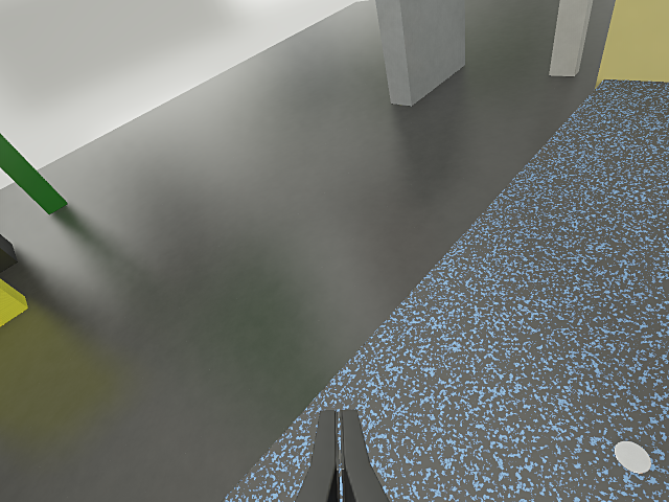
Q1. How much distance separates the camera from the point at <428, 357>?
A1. 36.5cm

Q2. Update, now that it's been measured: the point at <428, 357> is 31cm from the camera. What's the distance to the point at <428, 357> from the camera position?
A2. 31cm

